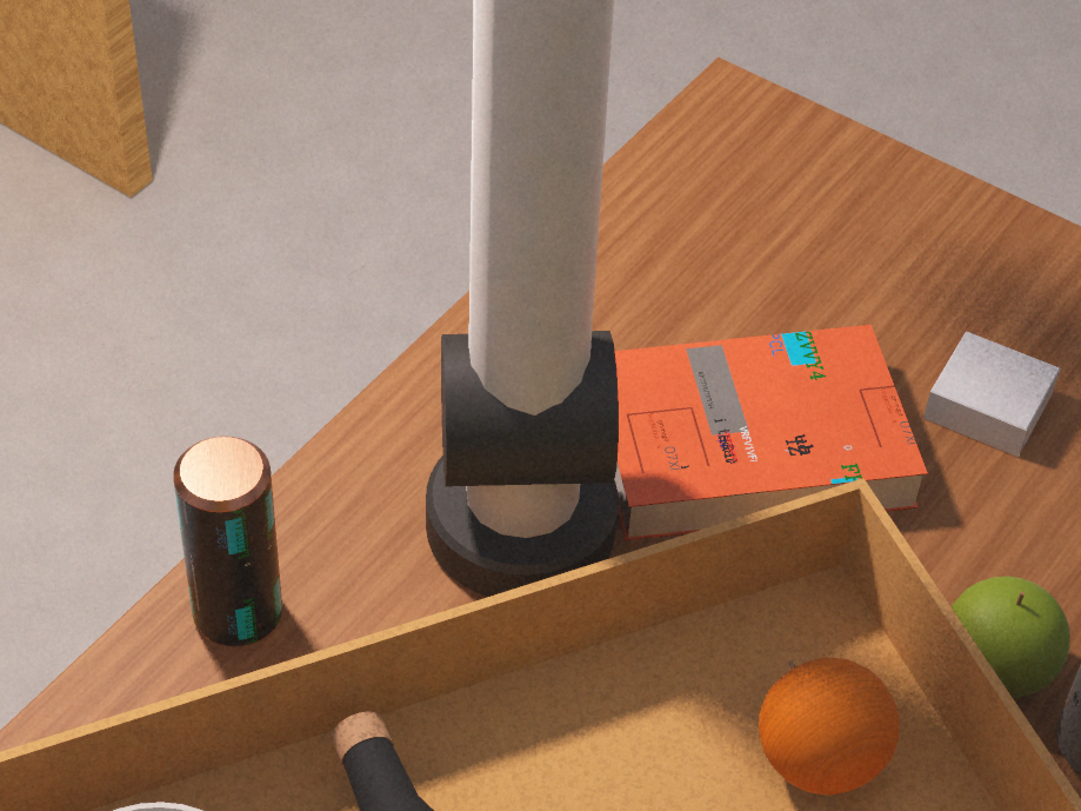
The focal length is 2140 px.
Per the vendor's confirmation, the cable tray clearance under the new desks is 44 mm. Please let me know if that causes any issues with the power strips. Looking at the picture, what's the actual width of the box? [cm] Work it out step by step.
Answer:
Depth ≈ 133.5 cm
Edges: (941, 372), (1041, 413)
Size in the image = √((1041 - 941)² + (413 - 372)²) = 108 px
True size = depth · size in the image / focal length = 133.5 · 108 / 2140 = 6.7 cm
